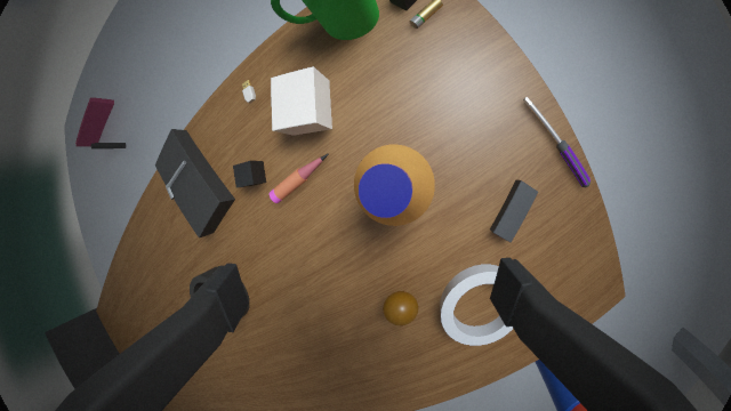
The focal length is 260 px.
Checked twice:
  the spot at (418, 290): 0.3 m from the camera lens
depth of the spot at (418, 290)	0.3 m
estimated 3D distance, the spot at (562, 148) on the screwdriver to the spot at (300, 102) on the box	0.3 m
